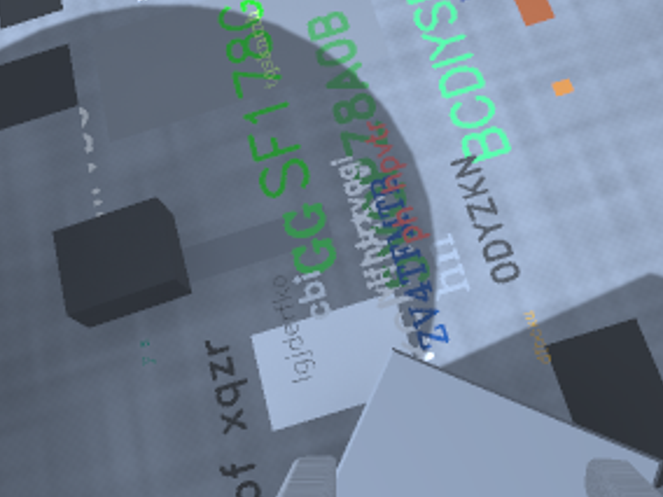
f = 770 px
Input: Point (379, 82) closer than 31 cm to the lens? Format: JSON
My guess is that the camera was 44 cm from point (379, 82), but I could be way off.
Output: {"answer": true}
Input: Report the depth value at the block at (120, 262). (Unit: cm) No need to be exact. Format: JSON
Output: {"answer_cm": 20}
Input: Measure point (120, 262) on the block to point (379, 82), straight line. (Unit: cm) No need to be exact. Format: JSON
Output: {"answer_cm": 9}
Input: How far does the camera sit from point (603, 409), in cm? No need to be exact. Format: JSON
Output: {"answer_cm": 18}
